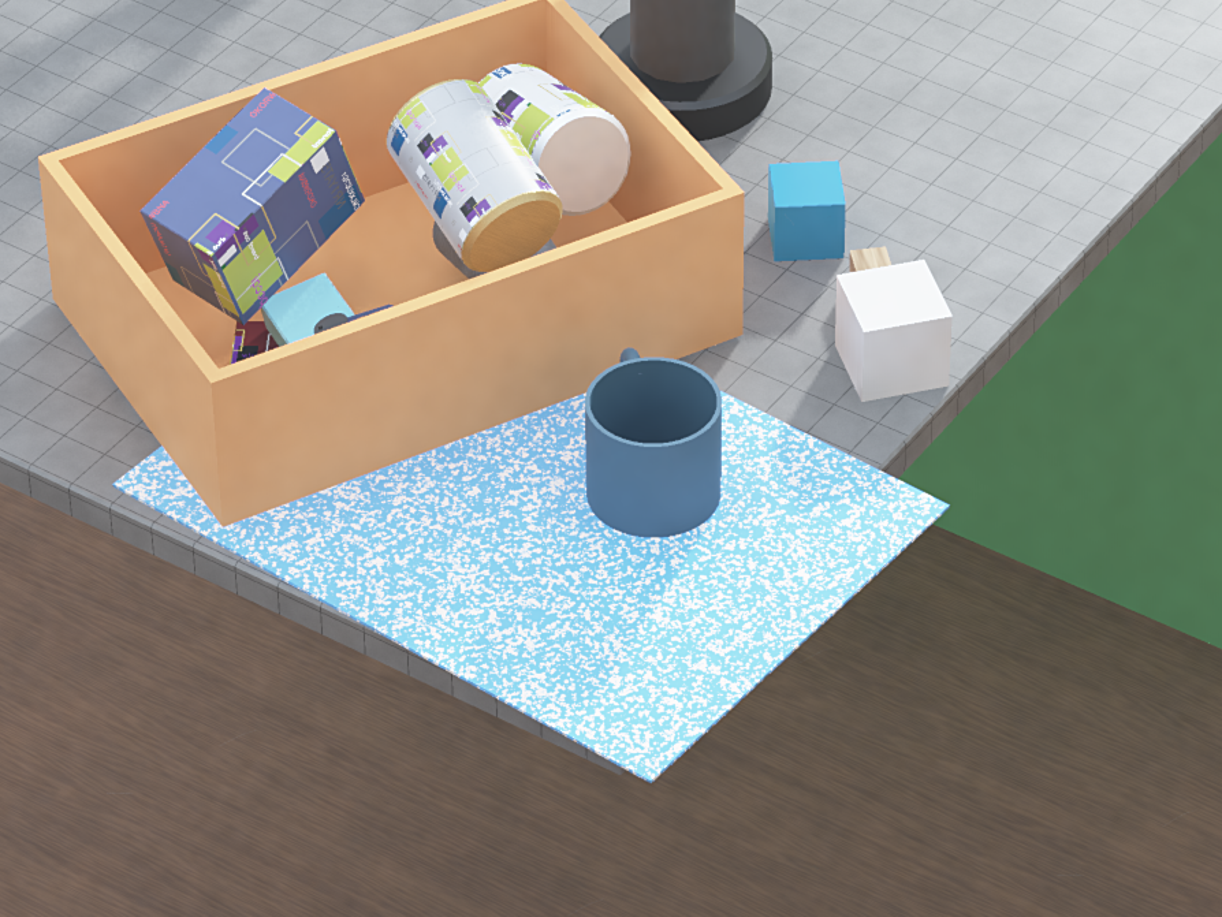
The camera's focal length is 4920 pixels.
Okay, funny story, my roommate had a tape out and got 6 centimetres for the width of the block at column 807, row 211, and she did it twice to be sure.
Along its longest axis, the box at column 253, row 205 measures 17 centimetres.
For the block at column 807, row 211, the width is 6 centimetres.
